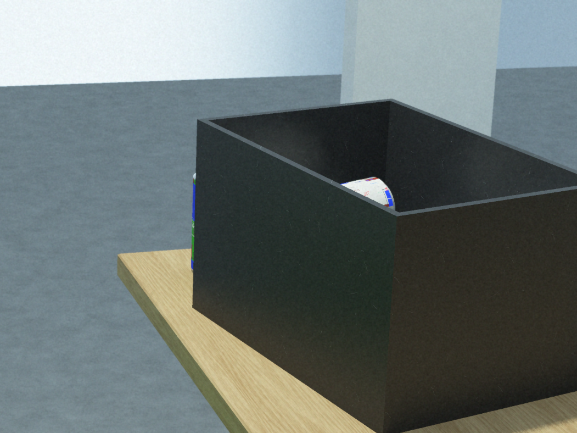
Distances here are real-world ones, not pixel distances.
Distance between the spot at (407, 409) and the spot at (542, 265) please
approx 0.2 m
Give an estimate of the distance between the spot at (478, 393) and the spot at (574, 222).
Straight line: 0.2 m.
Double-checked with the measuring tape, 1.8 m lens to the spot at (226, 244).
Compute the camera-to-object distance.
No need to estimate: it's 1.8 m.
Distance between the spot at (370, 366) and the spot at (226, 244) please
Straight line: 0.3 m.
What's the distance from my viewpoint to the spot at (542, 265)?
The camera is 1.6 m from the spot at (542, 265).
